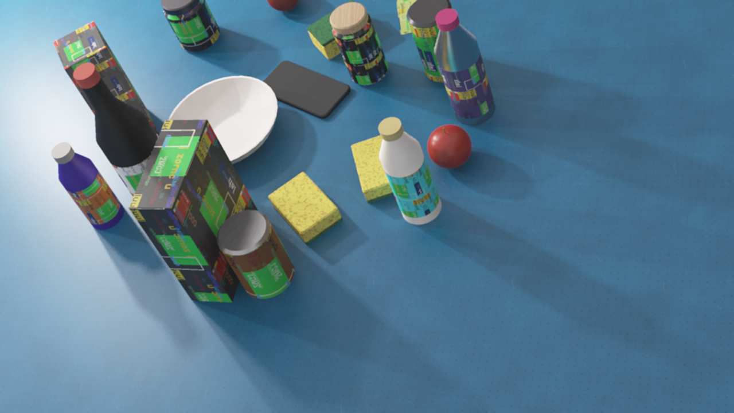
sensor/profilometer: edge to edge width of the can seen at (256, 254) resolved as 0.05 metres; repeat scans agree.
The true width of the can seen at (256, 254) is 0.05 metres.
